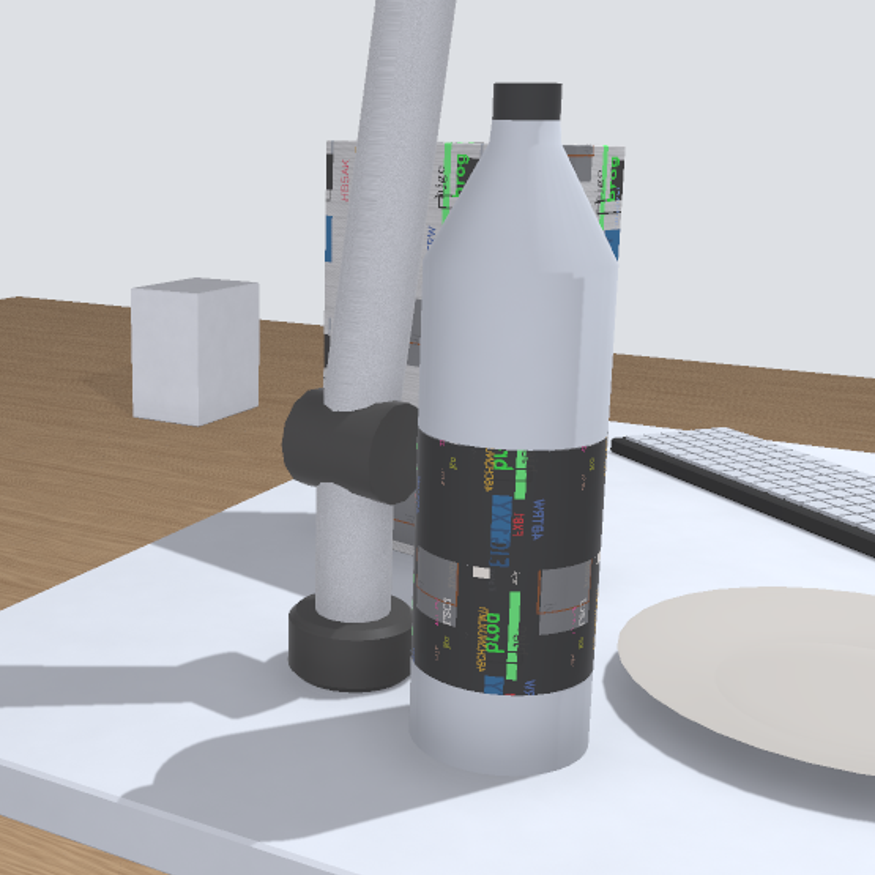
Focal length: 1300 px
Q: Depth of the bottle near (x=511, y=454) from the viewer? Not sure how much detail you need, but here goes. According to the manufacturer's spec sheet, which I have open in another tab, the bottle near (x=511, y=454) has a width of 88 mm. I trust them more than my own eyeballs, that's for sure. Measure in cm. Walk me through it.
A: Real size = 8.8 cm, as given
Edges: (418, 424), (607, 432)
Size in pixels = √((607 − 418)² + (432 − 424)²) = 189 px
Distance from the camera = focal length × real size / size in pixels = 1300 × 8.8 / 189 = 60.5 cm
